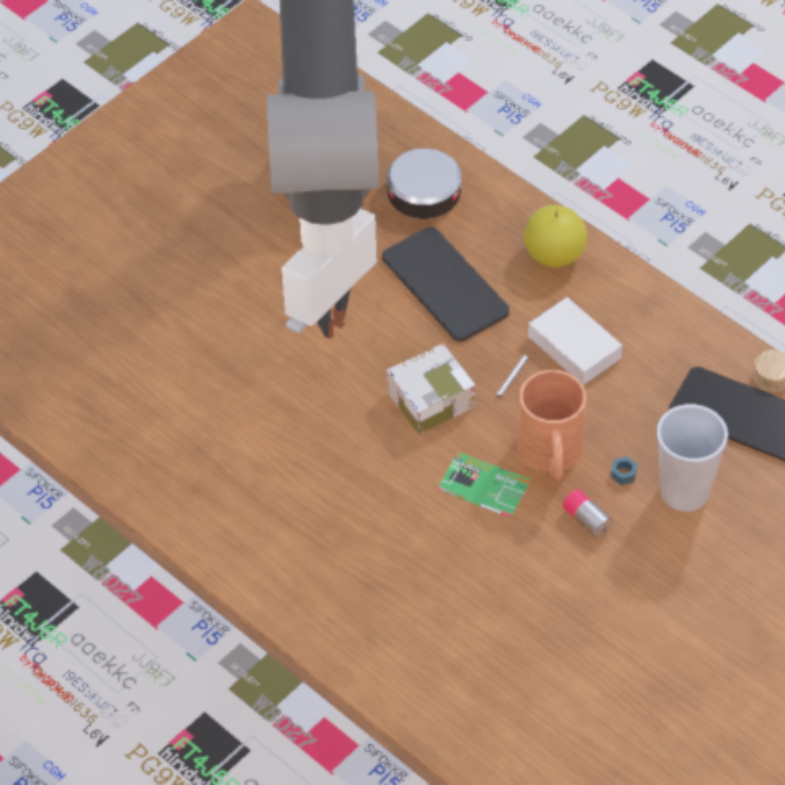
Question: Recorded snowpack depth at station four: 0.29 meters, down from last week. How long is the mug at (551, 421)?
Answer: I'd say 0.11 meters.

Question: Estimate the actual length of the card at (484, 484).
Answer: About 0.08 meters.

